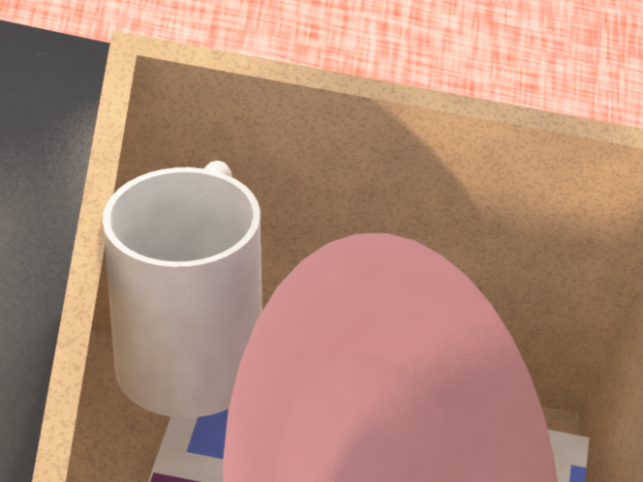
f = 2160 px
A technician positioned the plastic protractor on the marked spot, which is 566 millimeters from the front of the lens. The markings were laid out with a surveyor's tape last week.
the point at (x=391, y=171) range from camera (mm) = 1045
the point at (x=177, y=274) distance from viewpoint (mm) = 906
